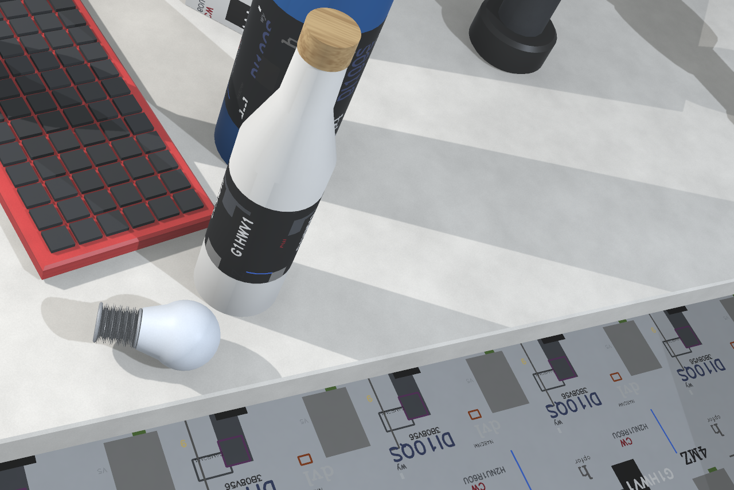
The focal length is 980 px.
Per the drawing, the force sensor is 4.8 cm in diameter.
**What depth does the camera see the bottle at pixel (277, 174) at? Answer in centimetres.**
55.3 cm

